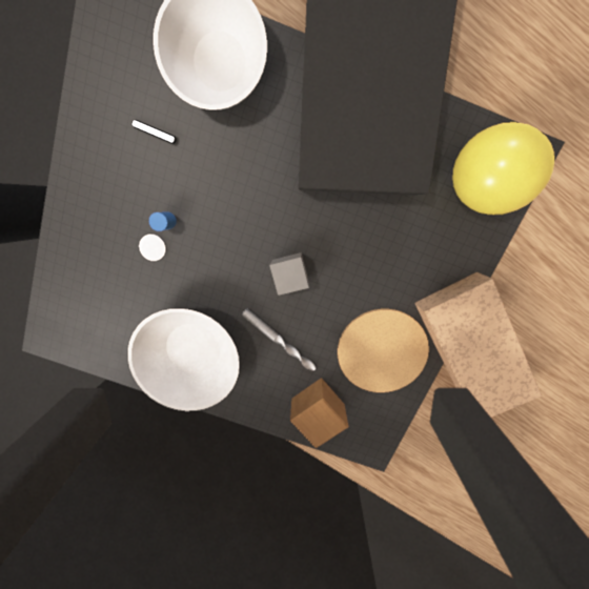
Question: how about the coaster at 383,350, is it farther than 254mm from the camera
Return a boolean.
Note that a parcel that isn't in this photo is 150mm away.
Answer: True

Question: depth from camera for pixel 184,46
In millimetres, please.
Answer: 266mm

